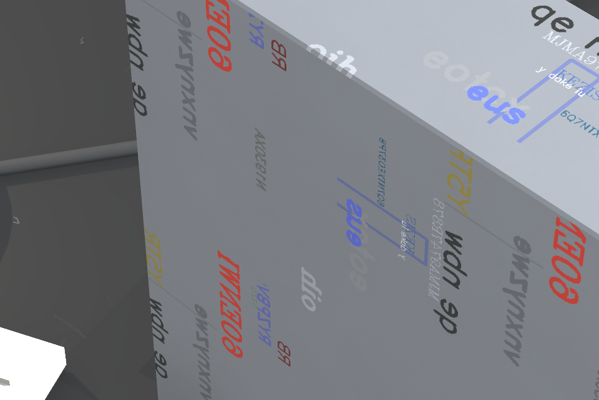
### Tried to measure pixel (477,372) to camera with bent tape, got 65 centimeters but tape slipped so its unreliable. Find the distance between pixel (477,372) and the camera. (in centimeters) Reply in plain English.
Maybe 55 cm.

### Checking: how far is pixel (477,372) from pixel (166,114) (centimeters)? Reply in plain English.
It's about 11.3 cm.

